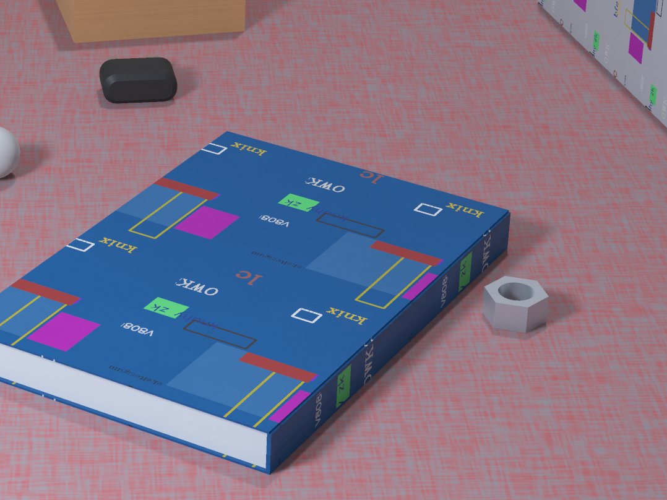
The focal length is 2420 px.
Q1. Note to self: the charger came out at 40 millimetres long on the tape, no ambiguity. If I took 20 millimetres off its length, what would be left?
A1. That would be 20 millimetres.

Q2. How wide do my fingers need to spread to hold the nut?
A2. 29 millimetres

